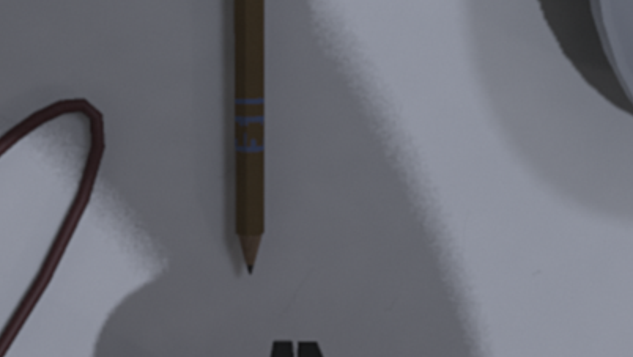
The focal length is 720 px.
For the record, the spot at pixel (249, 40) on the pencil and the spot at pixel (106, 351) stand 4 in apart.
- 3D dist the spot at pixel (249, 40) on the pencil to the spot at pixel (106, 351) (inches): 4
